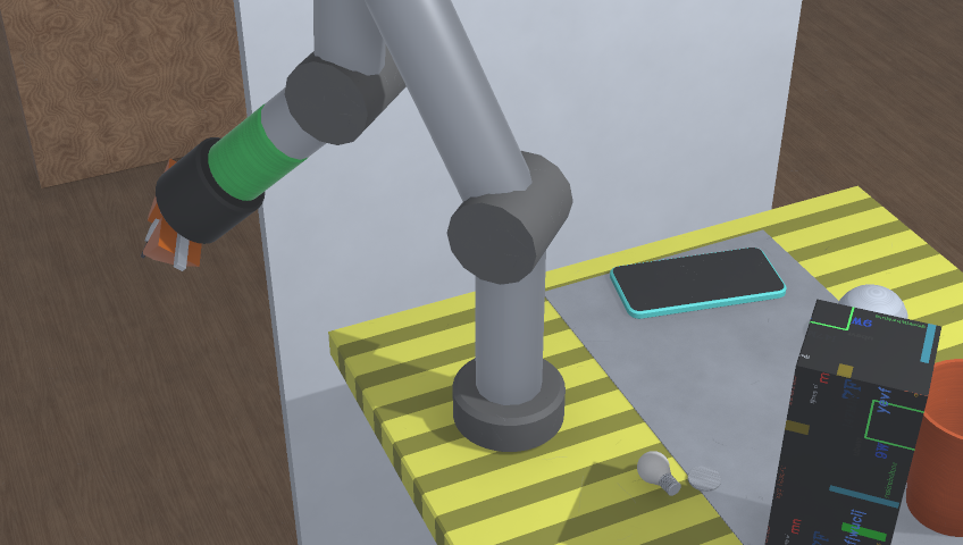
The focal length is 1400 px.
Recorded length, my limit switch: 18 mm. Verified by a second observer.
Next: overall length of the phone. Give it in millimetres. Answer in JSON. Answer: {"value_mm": 144}
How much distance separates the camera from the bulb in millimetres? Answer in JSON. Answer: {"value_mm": 1022}
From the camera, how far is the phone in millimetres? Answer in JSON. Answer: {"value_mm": 1219}
